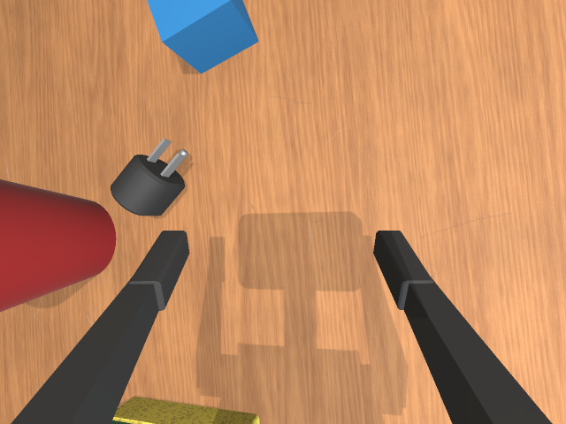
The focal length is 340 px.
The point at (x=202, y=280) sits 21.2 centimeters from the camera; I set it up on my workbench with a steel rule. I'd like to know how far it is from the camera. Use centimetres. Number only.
21.2
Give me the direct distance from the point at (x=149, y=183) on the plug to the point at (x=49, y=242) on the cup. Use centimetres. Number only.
5.9
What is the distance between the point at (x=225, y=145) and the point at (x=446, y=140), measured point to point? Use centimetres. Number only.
12.5
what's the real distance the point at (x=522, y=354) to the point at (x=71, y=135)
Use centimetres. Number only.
30.5
